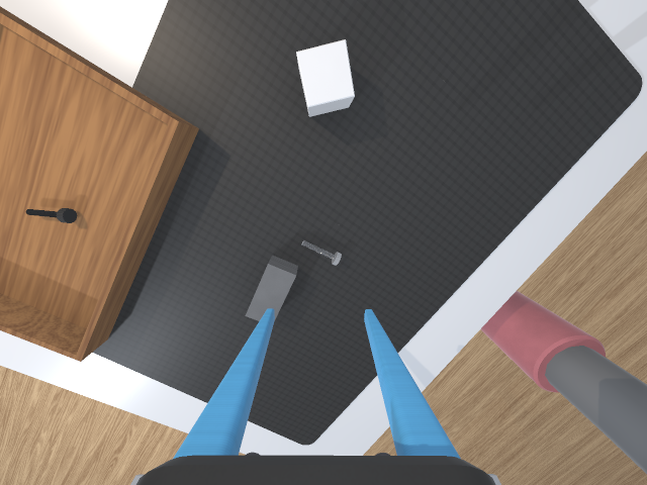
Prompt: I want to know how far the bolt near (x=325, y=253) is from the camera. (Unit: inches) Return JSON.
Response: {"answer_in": 10}

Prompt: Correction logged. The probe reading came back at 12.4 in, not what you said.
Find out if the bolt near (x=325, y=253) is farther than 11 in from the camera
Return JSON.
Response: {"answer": true}

